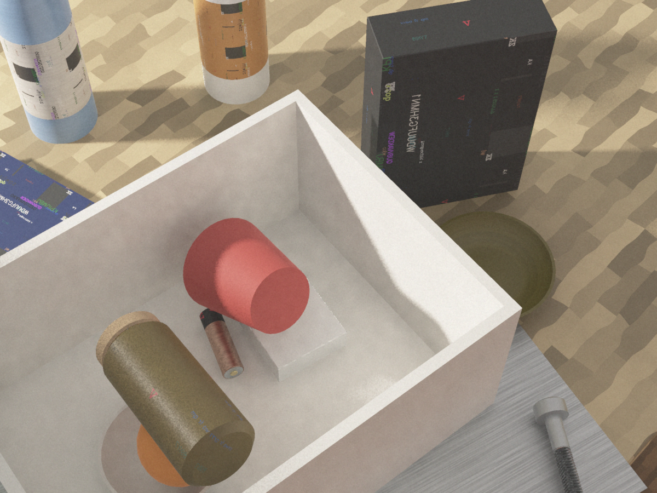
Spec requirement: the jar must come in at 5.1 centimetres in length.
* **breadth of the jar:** 6.4 centimetres
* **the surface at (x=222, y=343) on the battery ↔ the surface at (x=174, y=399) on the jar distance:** 18.2 centimetres
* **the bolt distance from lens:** 93.6 centimetres
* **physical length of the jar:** 16.2 centimetres
